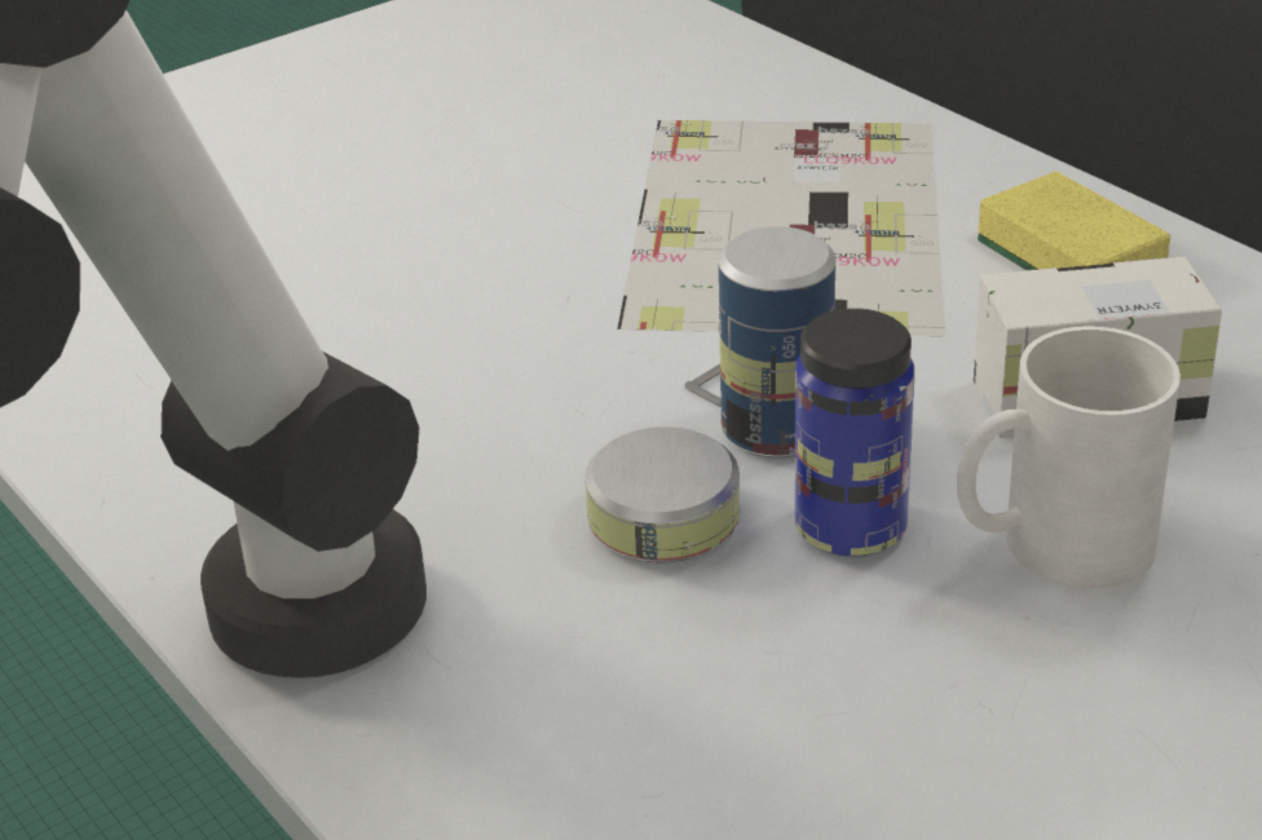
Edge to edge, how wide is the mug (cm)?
10.4
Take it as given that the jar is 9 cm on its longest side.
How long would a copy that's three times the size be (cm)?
27
